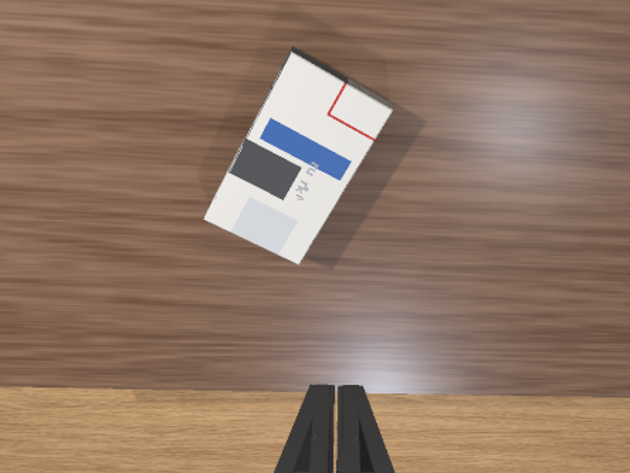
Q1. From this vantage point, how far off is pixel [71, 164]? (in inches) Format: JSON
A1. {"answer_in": 15.4}

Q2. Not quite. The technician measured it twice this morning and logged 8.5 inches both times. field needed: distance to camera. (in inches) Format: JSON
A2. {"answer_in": 8.5}

